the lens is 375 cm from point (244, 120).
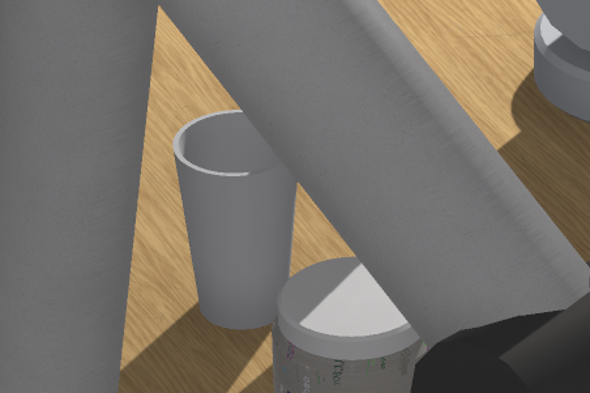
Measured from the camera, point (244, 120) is 375 cm away.
